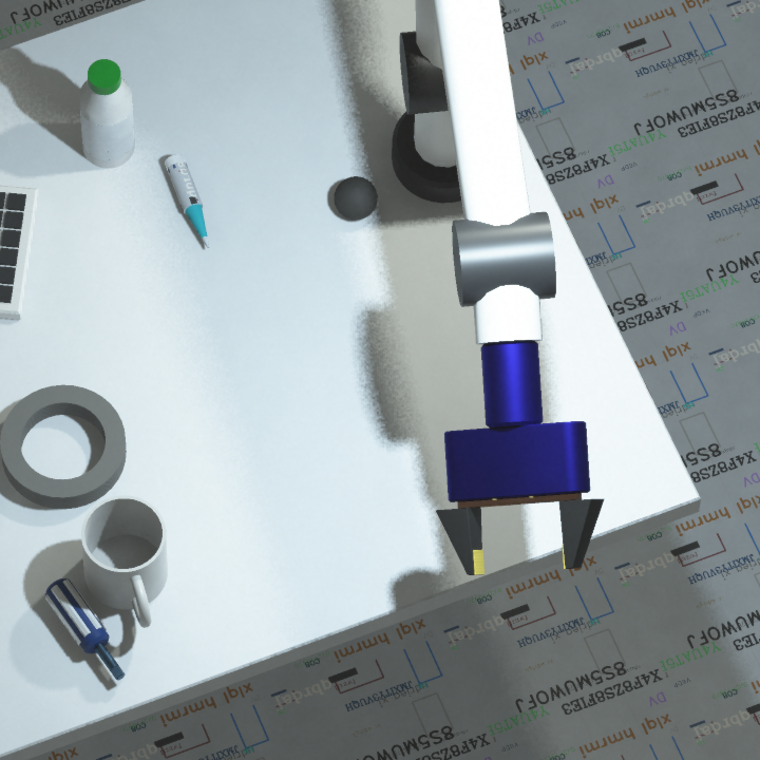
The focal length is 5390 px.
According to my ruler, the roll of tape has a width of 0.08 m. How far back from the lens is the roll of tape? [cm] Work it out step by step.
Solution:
Real size ≈ 8.0 cm, as given
Edges: (0, 447), (126, 447)
Size in the image = 126 − 0 = 126 px
Distance = focal length × real size ÷ size in the image = 5390 × 8.0 ÷ 126 = 342.2 cm
